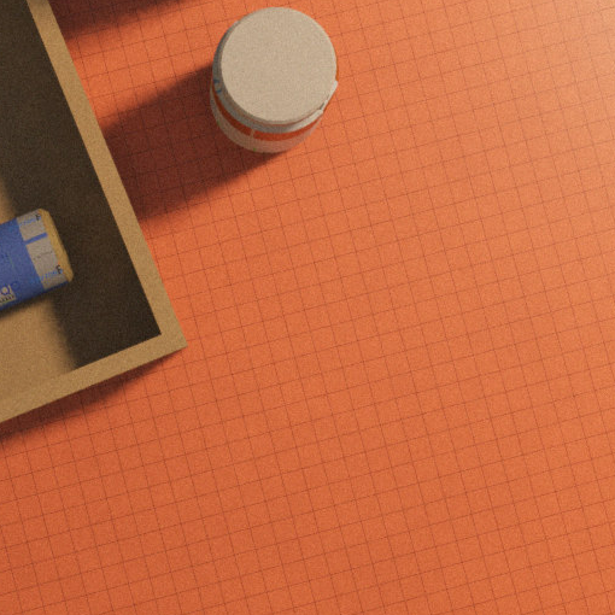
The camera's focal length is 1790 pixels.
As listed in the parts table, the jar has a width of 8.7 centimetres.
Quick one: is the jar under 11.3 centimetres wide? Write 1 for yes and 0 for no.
1
